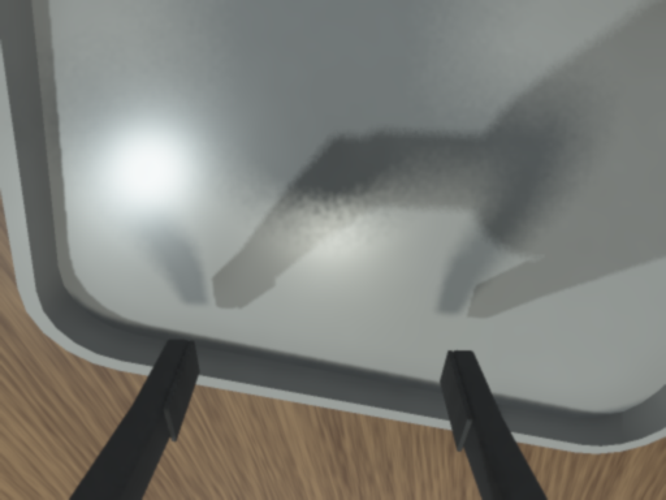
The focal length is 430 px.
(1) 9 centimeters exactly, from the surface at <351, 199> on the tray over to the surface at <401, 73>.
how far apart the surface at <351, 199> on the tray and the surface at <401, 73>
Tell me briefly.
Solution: 9 centimeters
